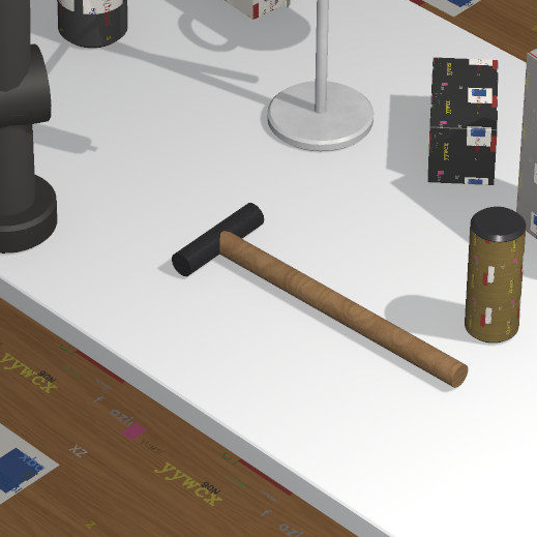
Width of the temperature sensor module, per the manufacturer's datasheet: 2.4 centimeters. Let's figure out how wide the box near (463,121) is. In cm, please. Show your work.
Depth ~ 337.0 cm
Endpoints: (431, 119), (497, 122)
Size in pixels = sqrt((497 - 431)**2 + (122 - 119)**2) = 66 px
Focal length ~ 3280 px
True size = depth * size in pixels / focal length = 337.0 * 66 / 3280 = 6.8 cm
